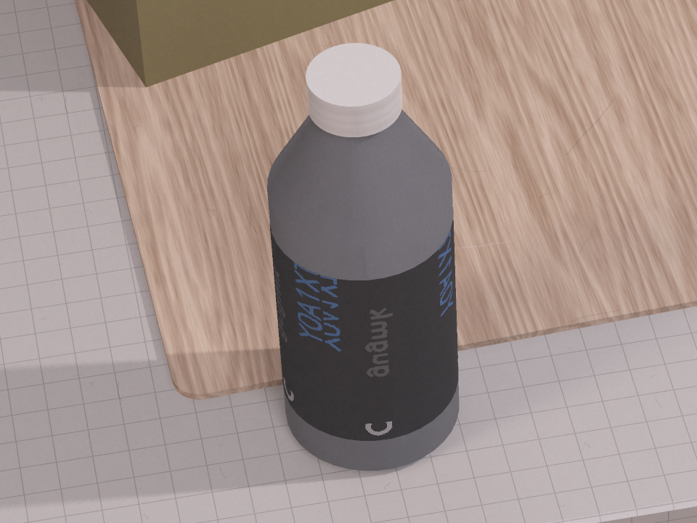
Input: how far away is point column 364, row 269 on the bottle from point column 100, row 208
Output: My estimate is 0.195 meters.
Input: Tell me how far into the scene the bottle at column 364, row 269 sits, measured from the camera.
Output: The camera is 1.152 meters from the bottle at column 364, row 269.
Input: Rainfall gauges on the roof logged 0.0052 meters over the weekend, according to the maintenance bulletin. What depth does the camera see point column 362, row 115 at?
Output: 1.125 meters from the camera.
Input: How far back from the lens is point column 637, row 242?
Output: Approximately 1.291 meters.
